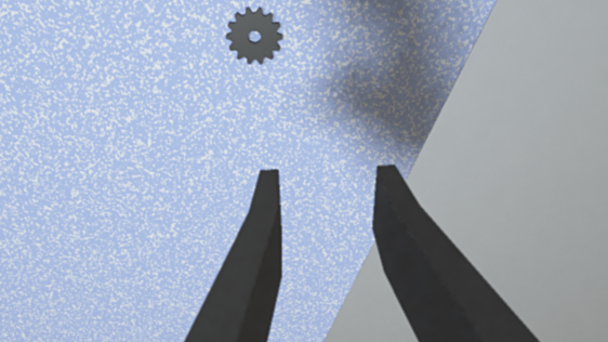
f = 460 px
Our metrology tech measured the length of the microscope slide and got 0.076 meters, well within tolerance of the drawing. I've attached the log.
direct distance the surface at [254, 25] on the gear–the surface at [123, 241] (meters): 0.274
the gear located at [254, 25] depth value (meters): 0.369
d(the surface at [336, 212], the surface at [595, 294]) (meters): 1.985
